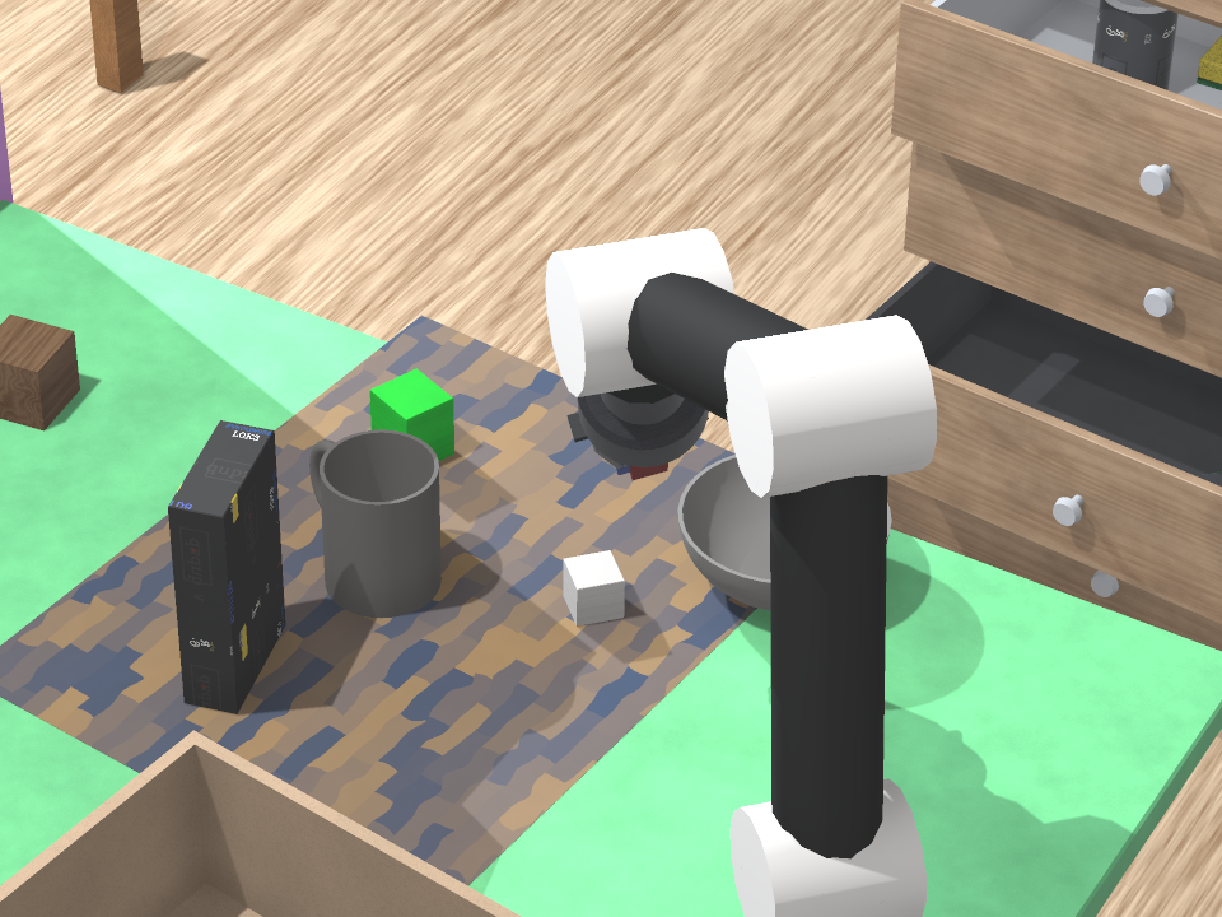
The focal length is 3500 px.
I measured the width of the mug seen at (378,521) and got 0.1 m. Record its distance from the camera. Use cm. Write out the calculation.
Real size ≈ 10.0 cm (from the question)
Opposite edges: (323, 525), (440, 521)
Size in pixels = √((440 - 323)² + (525 - 521)²) = 117 px
Depth = focal length × real size / size in pixels = 3500 × 10.0 / 117 = 299.1 cm
